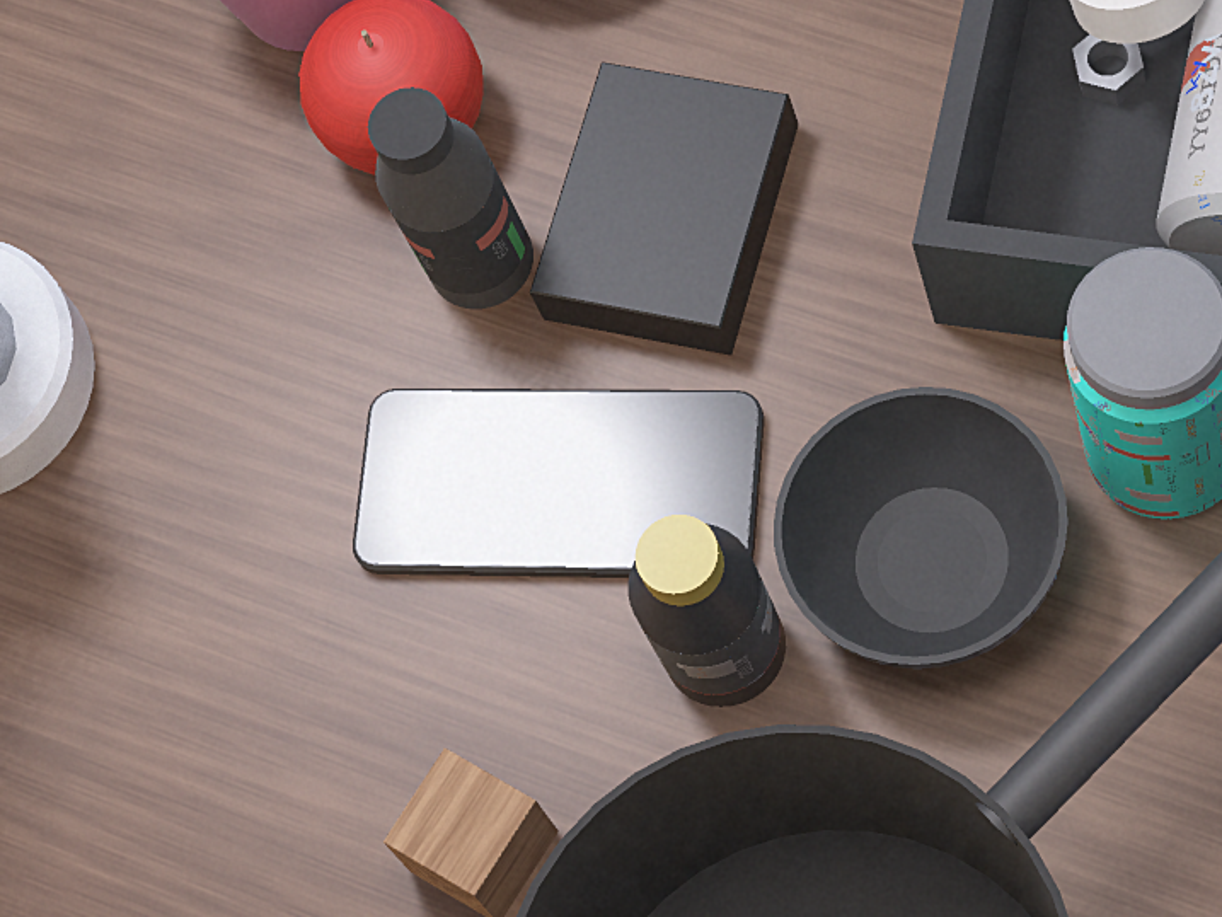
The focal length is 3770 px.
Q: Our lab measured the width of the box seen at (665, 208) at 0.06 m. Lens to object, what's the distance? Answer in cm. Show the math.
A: Actual size ≈ 6.0 cm, as given
Edges: (566, 178), (766, 235)
Size in pixels = √((766 - 566)² + (235 - 178)²) = 208 px
Distance = focal length × actual size / size in pixels = 3770 × 6.0 / 208 = 108.8 cm
